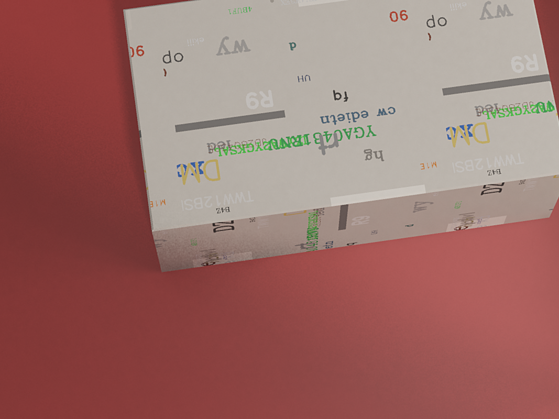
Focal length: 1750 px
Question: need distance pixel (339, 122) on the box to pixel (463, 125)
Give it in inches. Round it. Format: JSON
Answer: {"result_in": 2}

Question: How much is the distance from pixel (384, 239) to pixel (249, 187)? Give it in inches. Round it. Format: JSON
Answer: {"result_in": 3}

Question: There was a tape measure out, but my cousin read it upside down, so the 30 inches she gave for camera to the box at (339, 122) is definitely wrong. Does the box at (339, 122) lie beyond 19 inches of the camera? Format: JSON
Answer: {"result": true}

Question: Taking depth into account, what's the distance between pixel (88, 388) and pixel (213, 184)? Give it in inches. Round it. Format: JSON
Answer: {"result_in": 4}

